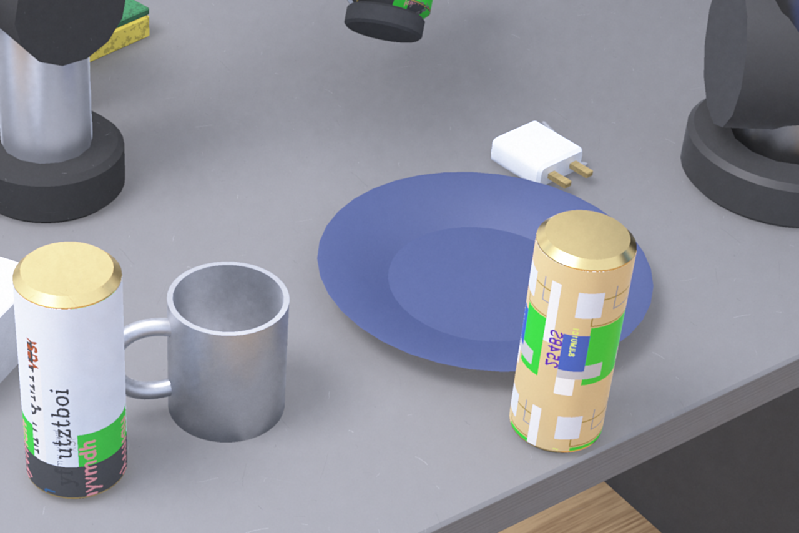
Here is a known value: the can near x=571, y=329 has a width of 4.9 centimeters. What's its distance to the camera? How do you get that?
Physical size = 4.9 cm (your figure)
Edges: (523, 324), (619, 338)
Size in pixels = sqrt((619 - 523)^2 + (338 - 324)^2) = 97 px
Focal length: about 1690 px
Distance = focal length * physical size / size in pixels = 1690 * 4.9 / 97 = 85.4 cm
